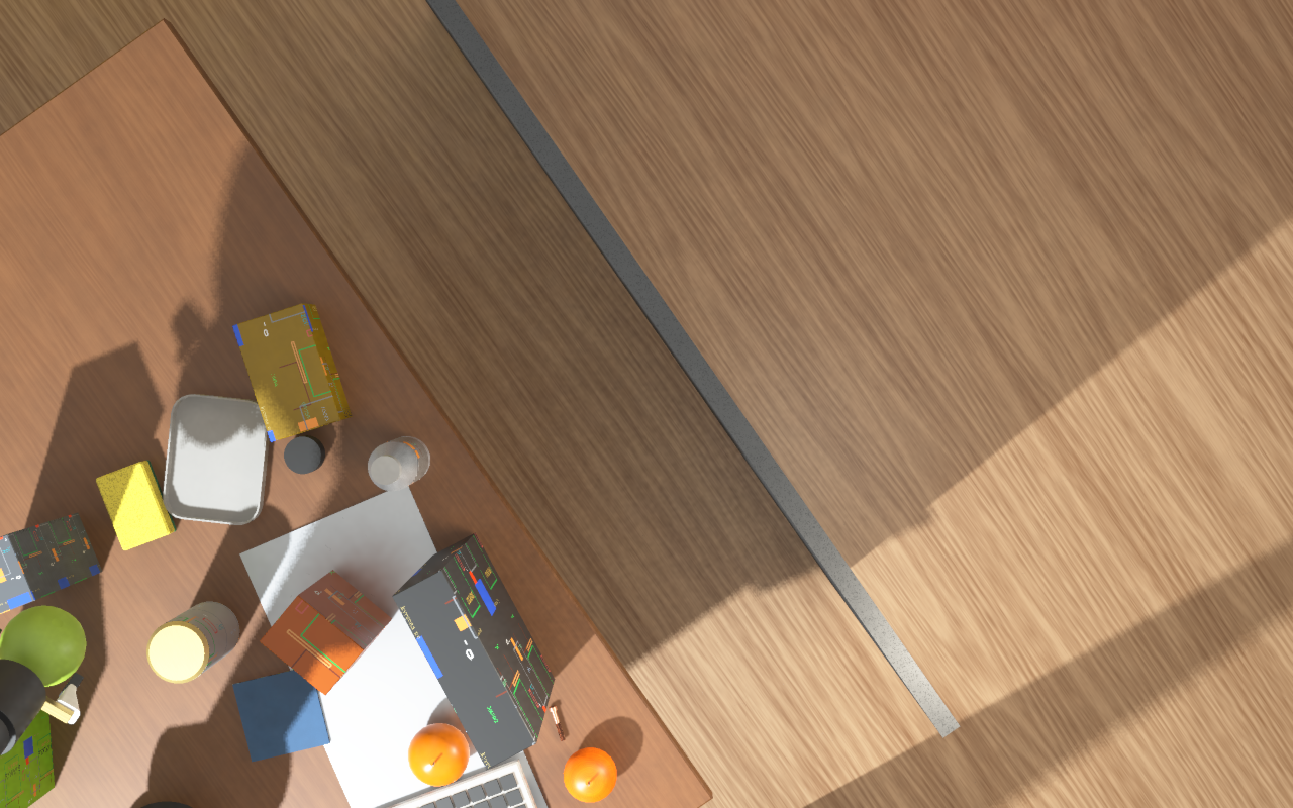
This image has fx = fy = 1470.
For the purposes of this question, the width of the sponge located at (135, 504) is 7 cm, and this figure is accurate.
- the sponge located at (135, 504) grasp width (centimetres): 7
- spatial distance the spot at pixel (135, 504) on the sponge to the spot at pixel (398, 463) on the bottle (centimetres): 37
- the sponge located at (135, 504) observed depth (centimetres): 181
